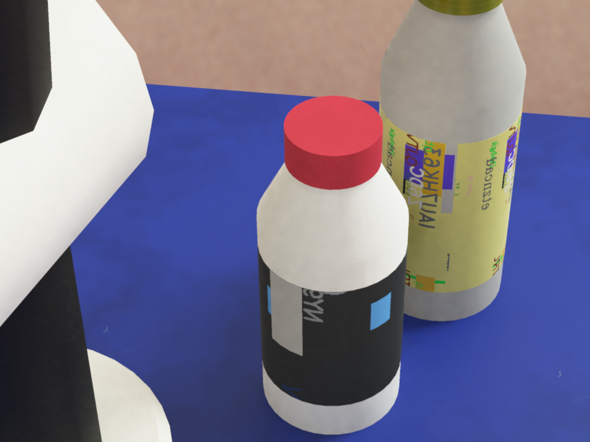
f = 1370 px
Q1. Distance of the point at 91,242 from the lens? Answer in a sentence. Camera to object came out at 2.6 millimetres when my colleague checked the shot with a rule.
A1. Roughly 547 millimetres. The 2.6 millimetres figure must have the wrong number or unit.

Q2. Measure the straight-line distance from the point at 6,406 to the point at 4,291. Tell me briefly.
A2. Roughly 60 millimetres.

